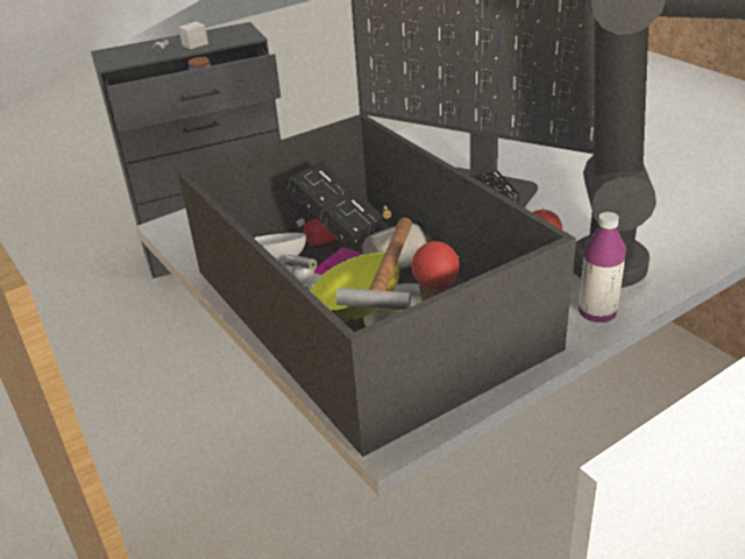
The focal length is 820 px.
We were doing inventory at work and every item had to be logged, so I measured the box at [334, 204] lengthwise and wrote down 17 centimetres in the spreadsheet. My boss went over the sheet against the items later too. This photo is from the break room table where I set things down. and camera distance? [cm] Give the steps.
True size = 17.0 cm (as stated)
Opposite edges: (301, 172), (368, 235)
Size in pixels = sqrt((368 - 301)**2 + (235 - 172)**2) = 92 px
Depth = focal length * true size / size in pixels = 820 * 17.0 / 92 = 151.5 cm
